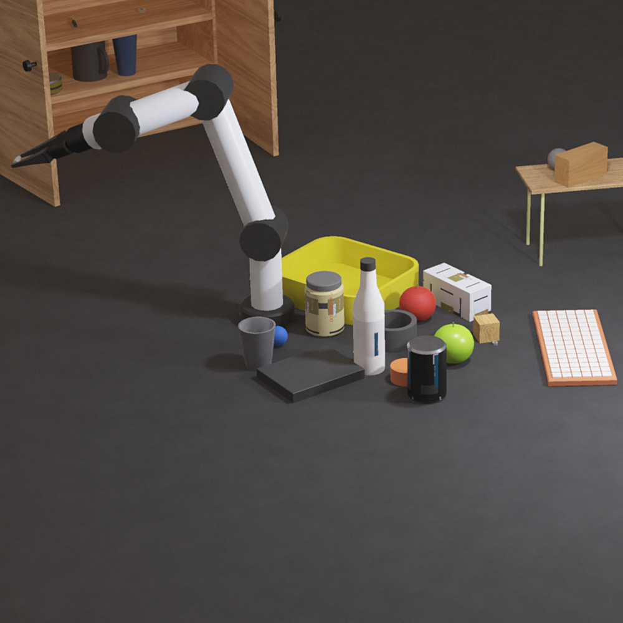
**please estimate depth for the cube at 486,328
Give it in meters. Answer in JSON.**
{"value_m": 3.97}

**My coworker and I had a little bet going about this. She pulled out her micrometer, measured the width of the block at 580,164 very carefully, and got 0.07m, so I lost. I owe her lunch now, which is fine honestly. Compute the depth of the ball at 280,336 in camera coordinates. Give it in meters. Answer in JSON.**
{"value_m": 3.82}

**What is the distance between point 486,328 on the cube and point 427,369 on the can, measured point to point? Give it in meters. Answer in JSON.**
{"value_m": 0.27}

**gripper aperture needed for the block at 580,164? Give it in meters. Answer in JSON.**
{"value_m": 0.07}

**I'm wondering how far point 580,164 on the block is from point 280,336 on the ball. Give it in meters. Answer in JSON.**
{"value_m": 0.74}

